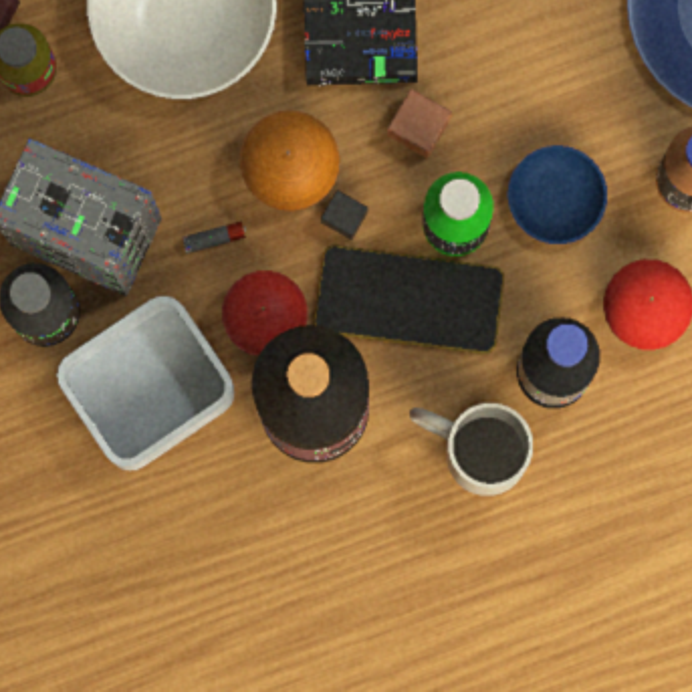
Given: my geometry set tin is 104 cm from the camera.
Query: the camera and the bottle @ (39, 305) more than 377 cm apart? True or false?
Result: false
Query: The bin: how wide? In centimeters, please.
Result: Probably around 12 cm.
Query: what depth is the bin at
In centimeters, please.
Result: Around 313 cm.
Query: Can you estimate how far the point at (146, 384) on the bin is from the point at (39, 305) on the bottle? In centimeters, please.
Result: That's roughly 17 cm.
